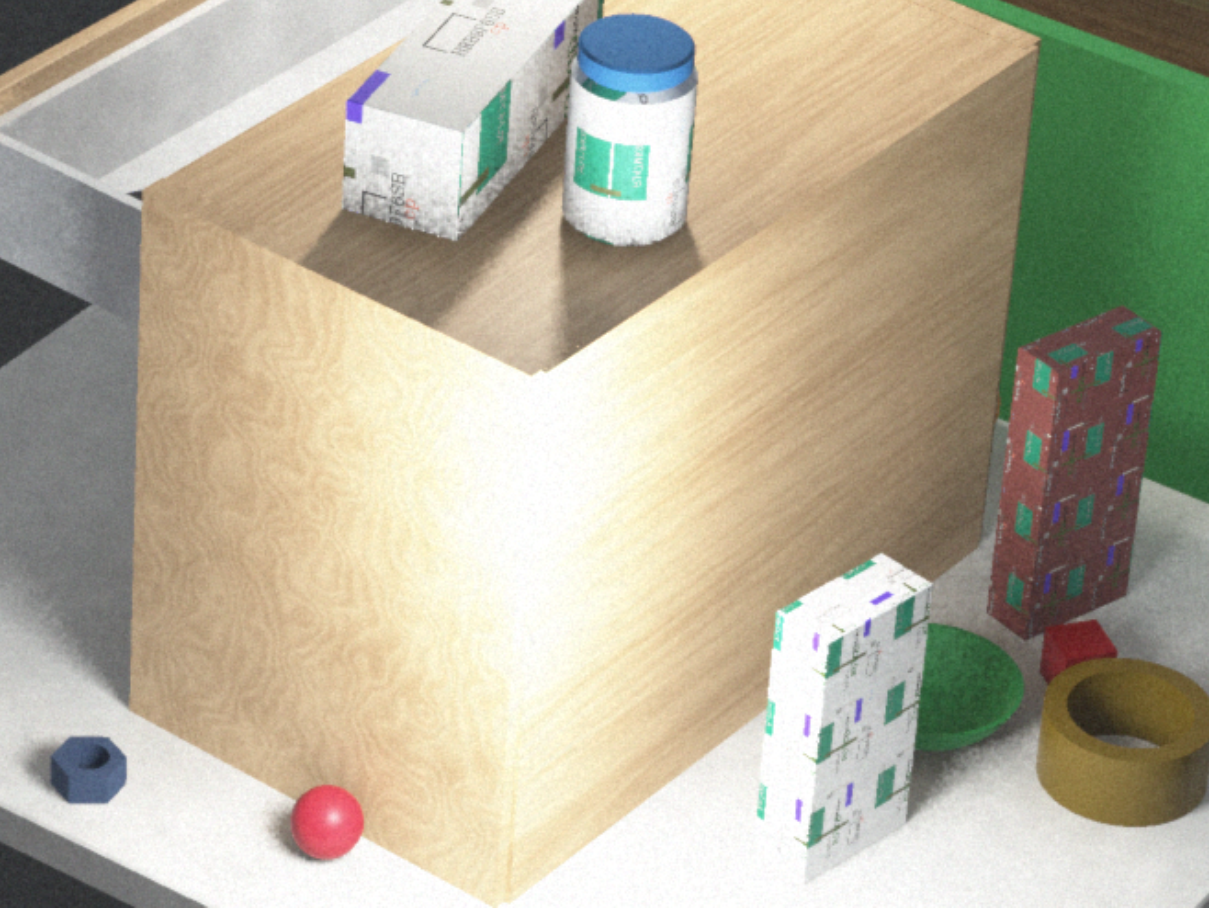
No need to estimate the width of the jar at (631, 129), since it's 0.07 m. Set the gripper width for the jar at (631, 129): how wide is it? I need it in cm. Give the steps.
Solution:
True size = 7.0 cm (as stated)
No estimate is needed, so the answer is 7.0 cm.
